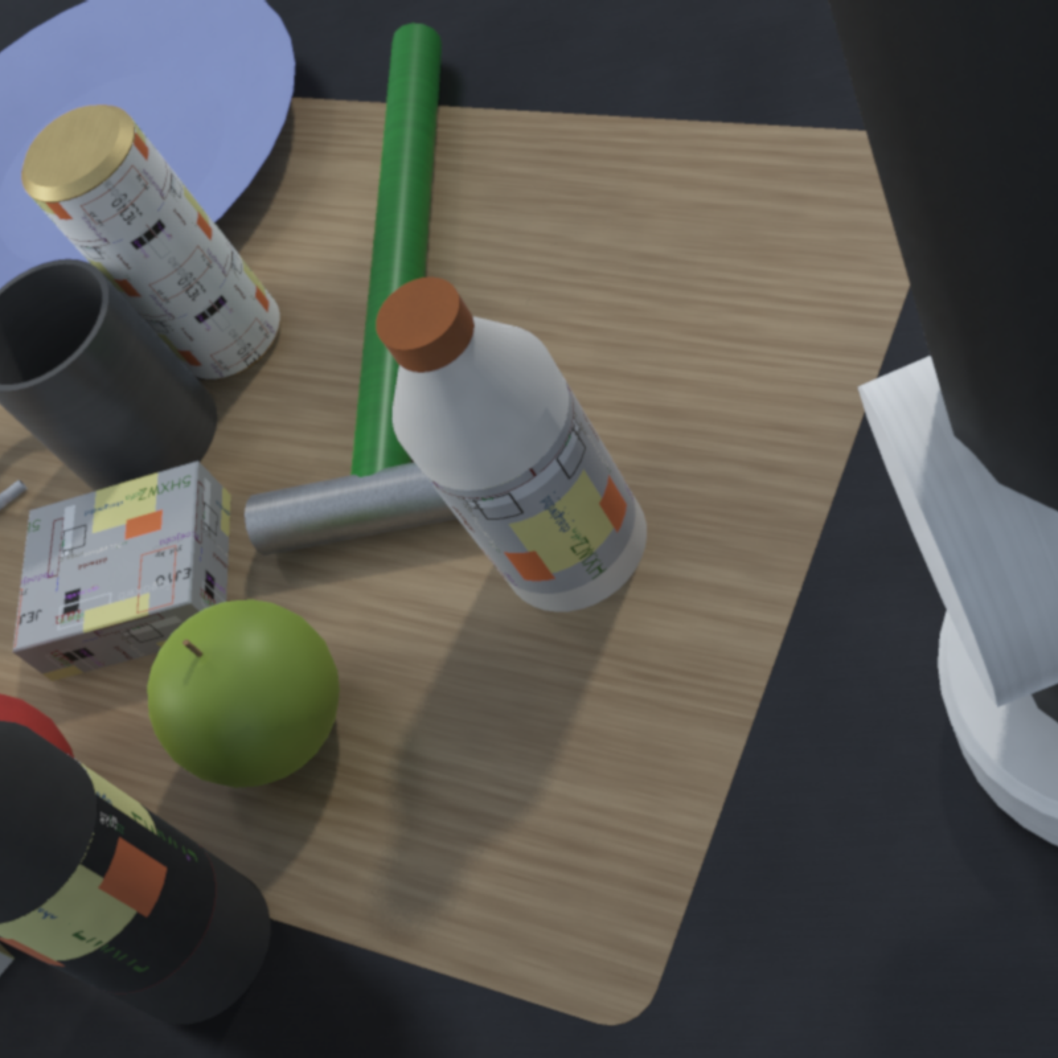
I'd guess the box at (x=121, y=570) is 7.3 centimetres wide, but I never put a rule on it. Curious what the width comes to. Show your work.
Distance: about 72.3 cm
Opposite edges: (18, 603), (228, 542)
Apparent size = sqrt((228 - 18)^2 + (603 - 542)^2) = 219 px
Focal length: about 1690 px
Real size = distance * apparent size / focal length = 72.3 * 219 / 1690 = 9.4 cm
